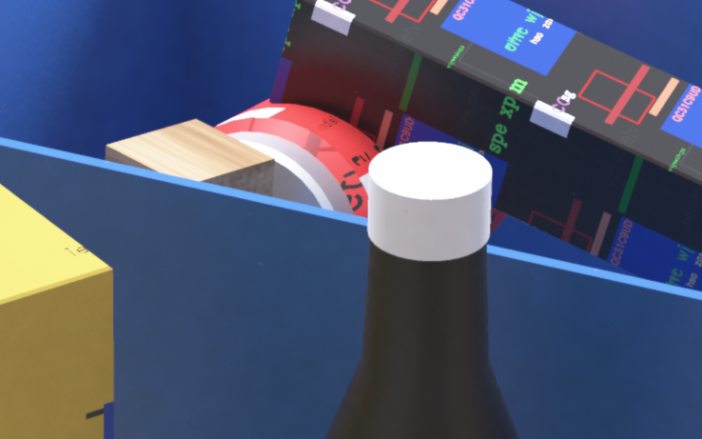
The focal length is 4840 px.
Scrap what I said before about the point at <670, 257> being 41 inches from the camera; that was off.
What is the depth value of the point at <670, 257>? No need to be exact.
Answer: ~56 inches
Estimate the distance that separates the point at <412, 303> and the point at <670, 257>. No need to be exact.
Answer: ~10 inches
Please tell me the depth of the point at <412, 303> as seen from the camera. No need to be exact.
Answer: ~47 inches
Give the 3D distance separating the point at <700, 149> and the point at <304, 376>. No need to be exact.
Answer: ~6 inches
